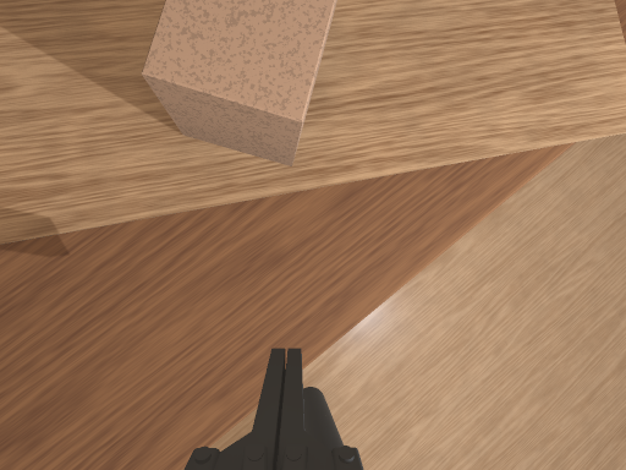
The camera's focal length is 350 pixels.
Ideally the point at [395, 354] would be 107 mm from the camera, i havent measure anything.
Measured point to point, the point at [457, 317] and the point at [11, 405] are 1119 mm apart.
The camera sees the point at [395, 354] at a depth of 1082 mm.
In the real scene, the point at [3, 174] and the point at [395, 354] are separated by 1053 mm, point to point.
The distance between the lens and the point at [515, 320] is 1138 mm.
